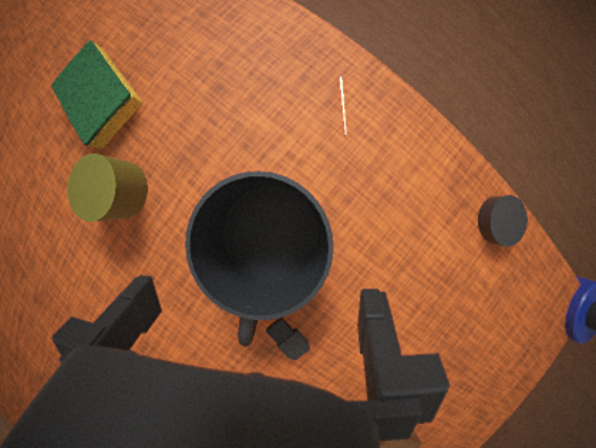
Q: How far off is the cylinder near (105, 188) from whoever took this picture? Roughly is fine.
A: The depth is 0.21 m.
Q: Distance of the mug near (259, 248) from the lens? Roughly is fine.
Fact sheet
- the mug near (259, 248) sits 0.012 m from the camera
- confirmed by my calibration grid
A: That 0.012 m doesn't fit this picture. I'd estimate 0.26 m.
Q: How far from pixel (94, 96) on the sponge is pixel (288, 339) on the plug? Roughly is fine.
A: Just about 0.29 m.
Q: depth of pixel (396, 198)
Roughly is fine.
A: It's about 0.26 m away.
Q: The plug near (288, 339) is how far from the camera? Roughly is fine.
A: About 0.26 m from the camera.
